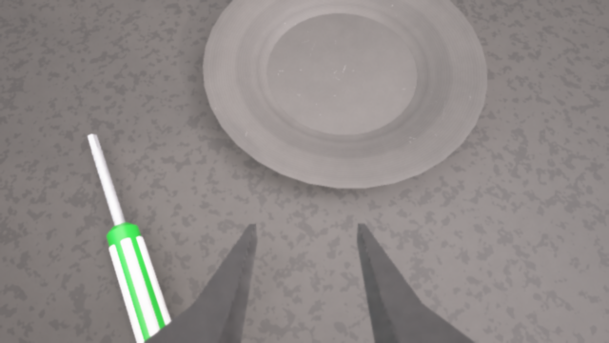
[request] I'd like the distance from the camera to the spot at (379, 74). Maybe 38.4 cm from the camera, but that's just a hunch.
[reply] 19.8 cm.
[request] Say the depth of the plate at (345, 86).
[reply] 19.5 cm.
